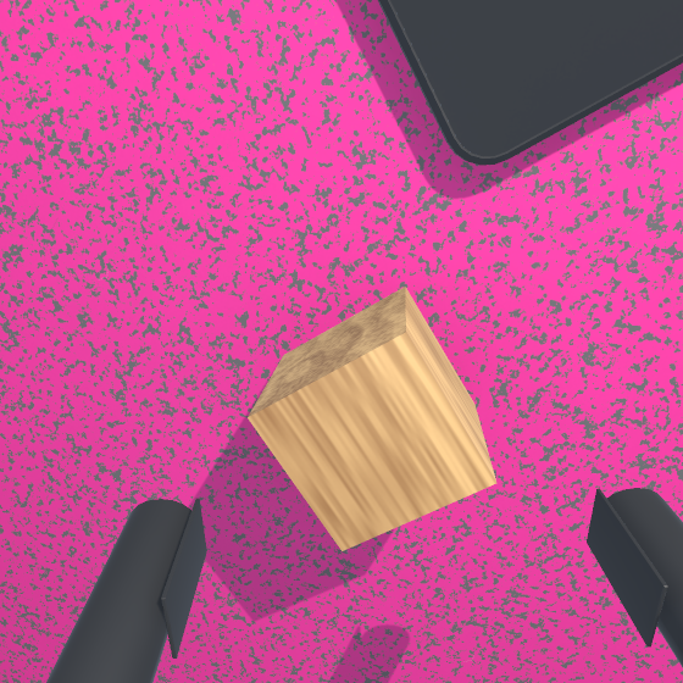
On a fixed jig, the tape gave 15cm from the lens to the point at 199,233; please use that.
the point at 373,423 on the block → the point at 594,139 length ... 8.5cm
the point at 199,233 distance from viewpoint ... 15cm
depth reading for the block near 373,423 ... 11.9cm
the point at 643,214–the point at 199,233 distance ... 11.3cm
